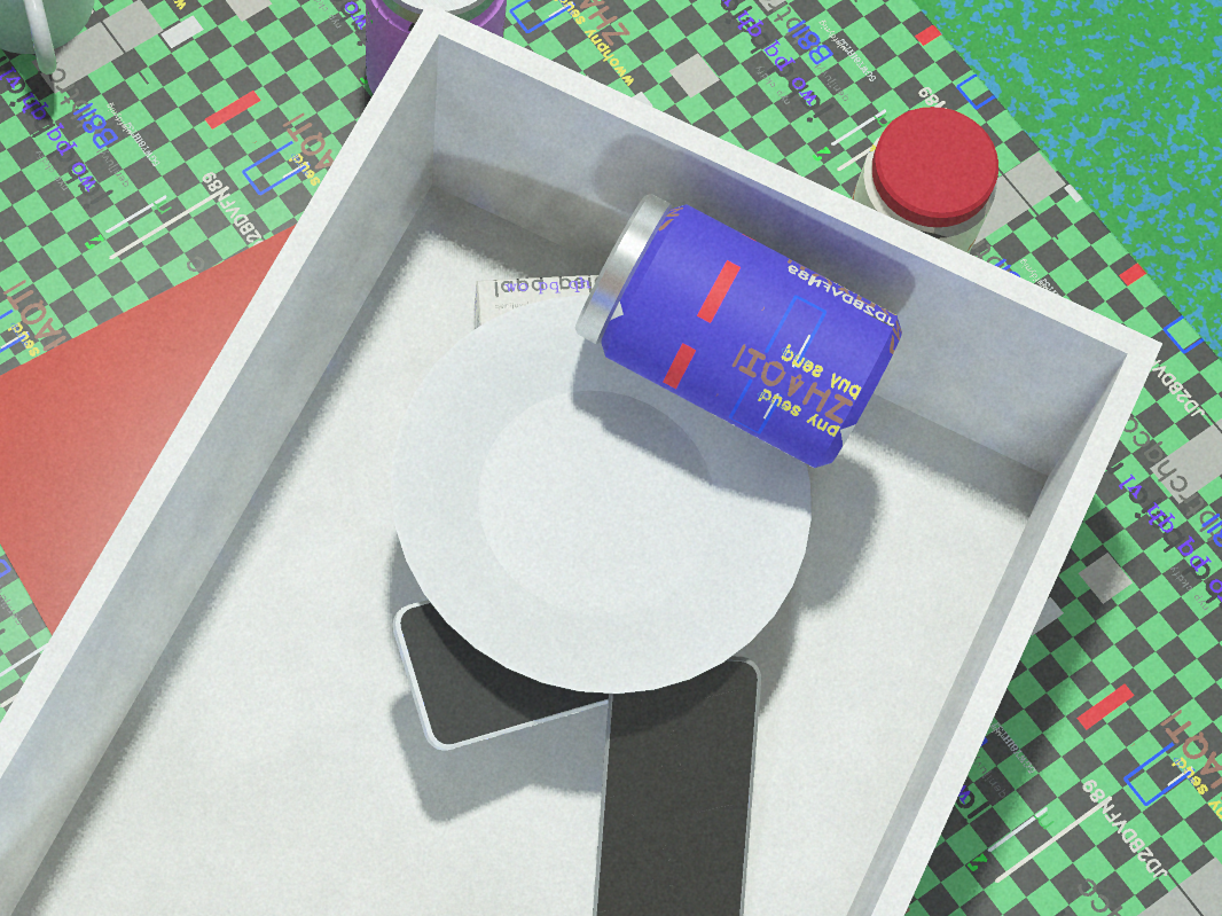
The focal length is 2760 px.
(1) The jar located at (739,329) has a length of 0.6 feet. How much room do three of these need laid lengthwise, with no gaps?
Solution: 1.8 feet.
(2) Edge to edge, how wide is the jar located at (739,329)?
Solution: 0.4 feet.
